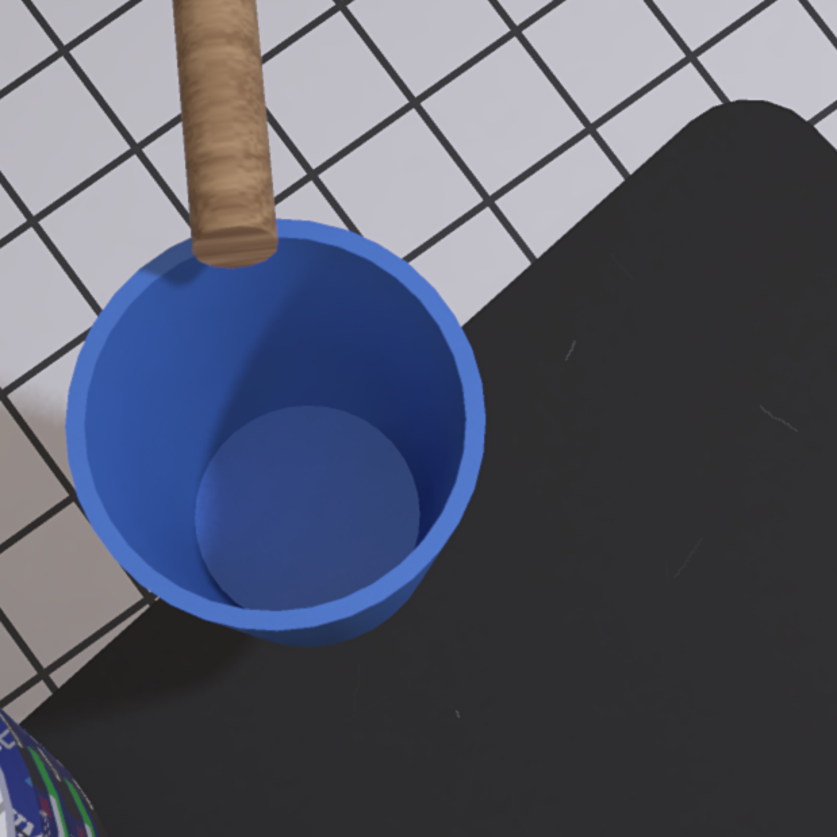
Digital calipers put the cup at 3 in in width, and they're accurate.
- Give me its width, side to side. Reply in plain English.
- The true width of the cup is 3 in.
